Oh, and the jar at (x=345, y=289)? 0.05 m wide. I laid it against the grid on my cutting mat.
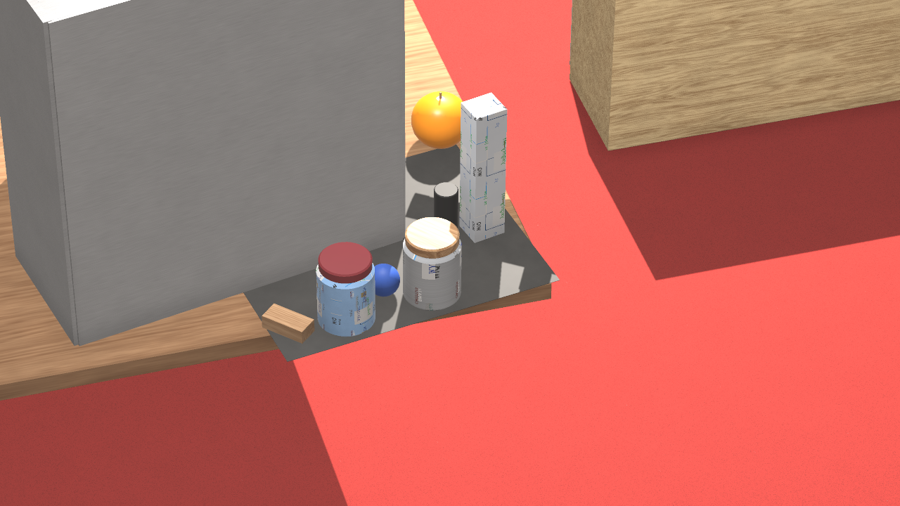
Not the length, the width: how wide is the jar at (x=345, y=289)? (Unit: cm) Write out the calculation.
Real size ~ 5.0 cm (as stated)
No estimate is needed, so the answer is 5.0 cm.
